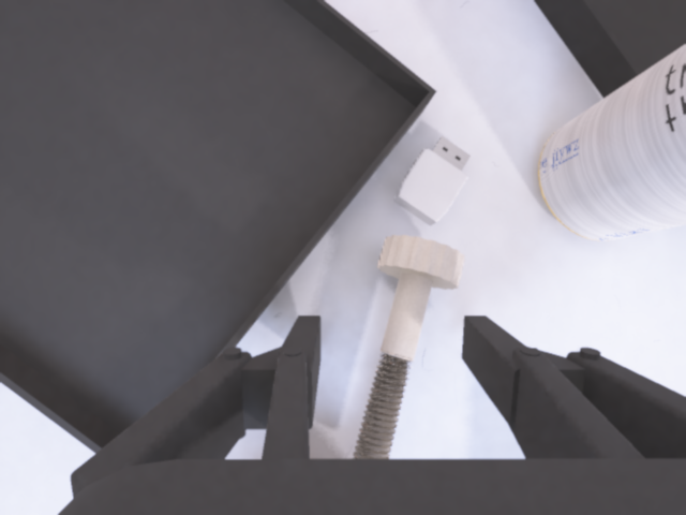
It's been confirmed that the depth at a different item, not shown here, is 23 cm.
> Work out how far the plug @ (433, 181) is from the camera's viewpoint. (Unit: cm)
about 14.7 centimetres
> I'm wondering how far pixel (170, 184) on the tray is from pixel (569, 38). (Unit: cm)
about 18.1 centimetres
